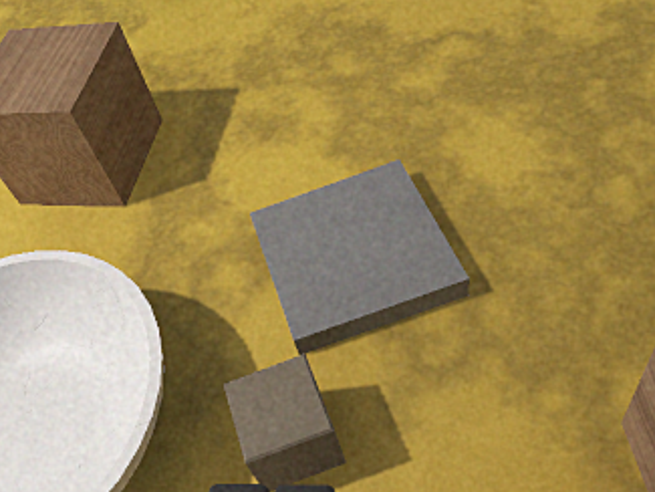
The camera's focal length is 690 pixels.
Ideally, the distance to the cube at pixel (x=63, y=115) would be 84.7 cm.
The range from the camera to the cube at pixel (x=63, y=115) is 19.5 cm.
